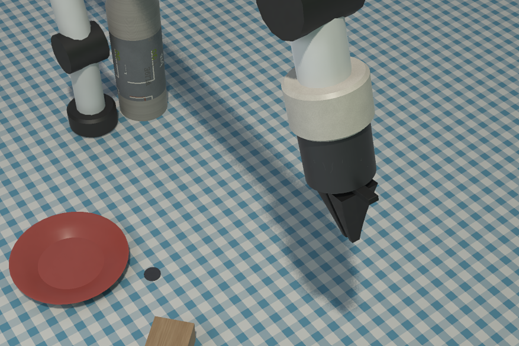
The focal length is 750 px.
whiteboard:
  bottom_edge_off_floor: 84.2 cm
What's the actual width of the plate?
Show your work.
Distance ≈ 96.3 cm
Edge pixels: (10, 274), (127, 241)
Apparent size = √((127 − 10)² + (274 − 241)²) = 122 px
True size = distance × apparent size ÷ focal length = 96.3 × 122 ÷ 750 = 15.7 cm
